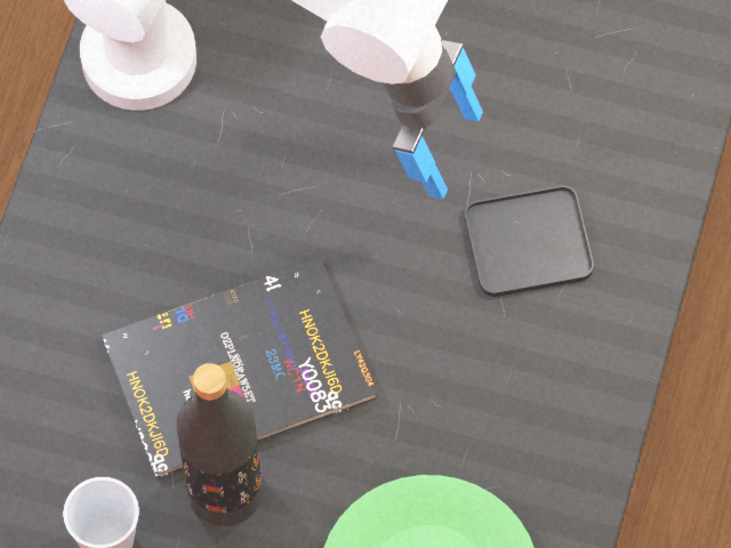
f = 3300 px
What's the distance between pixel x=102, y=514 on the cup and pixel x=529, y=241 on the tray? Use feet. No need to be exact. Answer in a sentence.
Pixel x=102, y=514 on the cup and pixel x=529, y=241 on the tray are 2 feet apart.

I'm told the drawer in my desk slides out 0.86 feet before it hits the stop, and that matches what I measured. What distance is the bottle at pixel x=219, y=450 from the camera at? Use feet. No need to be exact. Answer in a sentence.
The range from the camera to the bottle at pixel x=219, y=450 is 10 feet.

